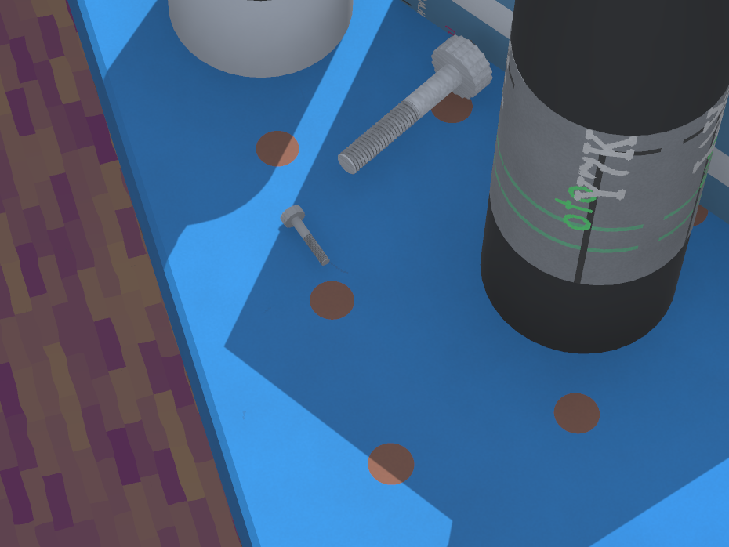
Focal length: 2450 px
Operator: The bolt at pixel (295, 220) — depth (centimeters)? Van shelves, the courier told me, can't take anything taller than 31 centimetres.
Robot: 74 centimetres.
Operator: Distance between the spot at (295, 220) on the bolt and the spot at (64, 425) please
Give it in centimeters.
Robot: 85 centimetres.
